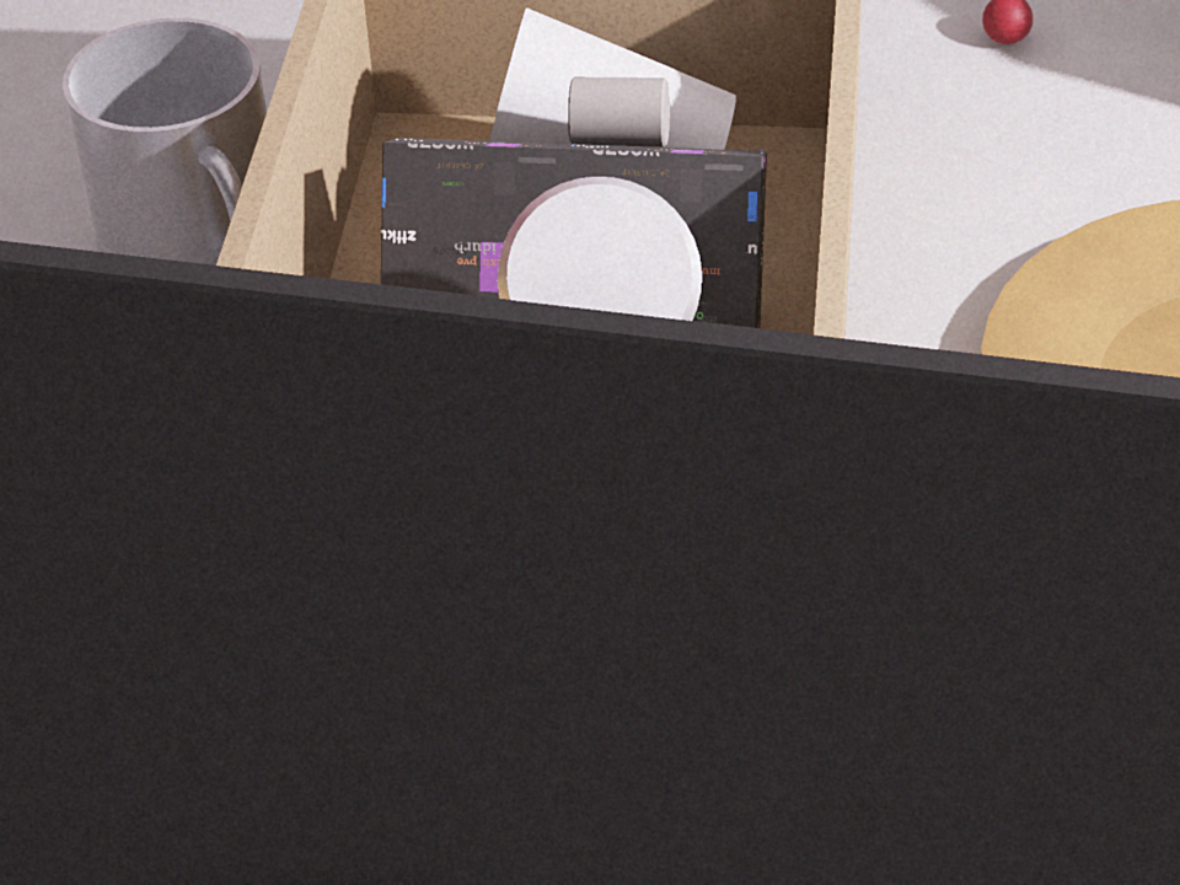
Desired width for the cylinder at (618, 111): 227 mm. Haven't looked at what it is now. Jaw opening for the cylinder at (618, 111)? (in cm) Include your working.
Distance from the camera ≈ 119.4 cm
Edge pixels: (618, 144), (619, 78)
Span in the image = √((619 - 618)² + (144 - 78)²) = 66 px
Focal length ≈ 2620 px
Real span = distance from the camera · span in the image / focal length = 119.4 · 66 / 2620 = 3.0 cm
